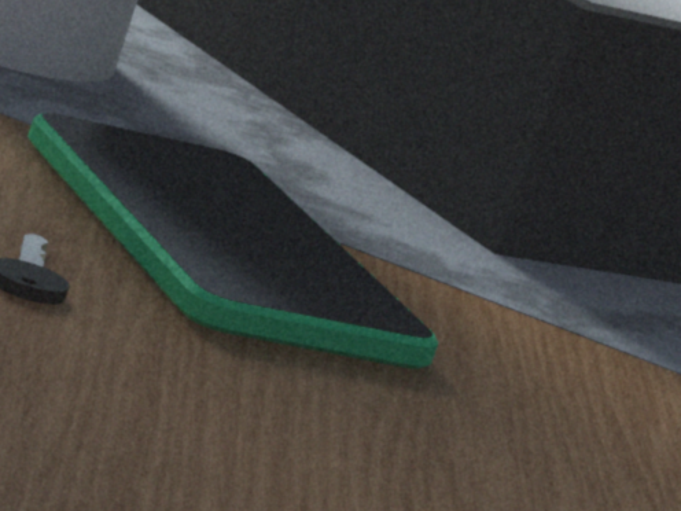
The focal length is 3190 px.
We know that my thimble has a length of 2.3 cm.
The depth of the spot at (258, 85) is 102.8 cm.
